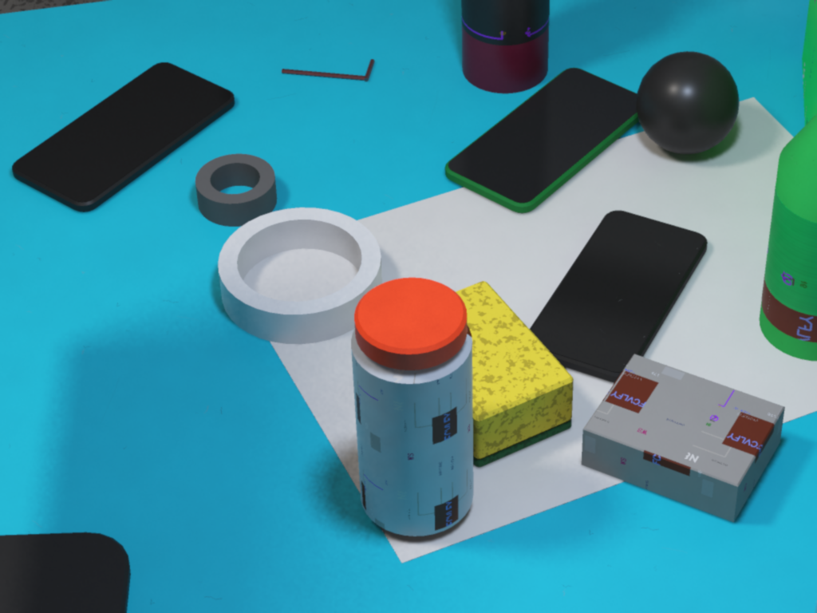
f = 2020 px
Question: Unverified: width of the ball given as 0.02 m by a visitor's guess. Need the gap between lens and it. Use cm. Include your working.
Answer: Physical span ≈ 6.5 cm
Endpoints: (648, 70), (727, 134)
Span in the image = sqrt((727 - 648)^2 + (134 - 70)^2) = 102 px
Distance = focal length * physical span / span in the image = 2020 * 6.5 / 102 = 128.7 cm
